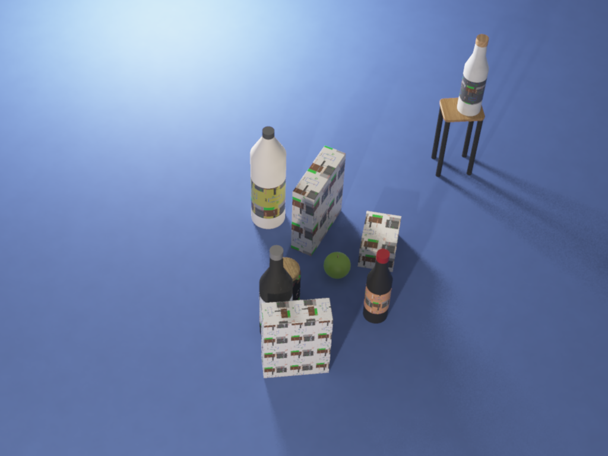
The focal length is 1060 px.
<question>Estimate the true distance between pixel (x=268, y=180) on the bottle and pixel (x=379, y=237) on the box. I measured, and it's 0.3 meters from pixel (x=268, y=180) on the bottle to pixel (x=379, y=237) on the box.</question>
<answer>0.3 meters</answer>
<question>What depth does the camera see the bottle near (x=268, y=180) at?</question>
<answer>2.51 meters</answer>
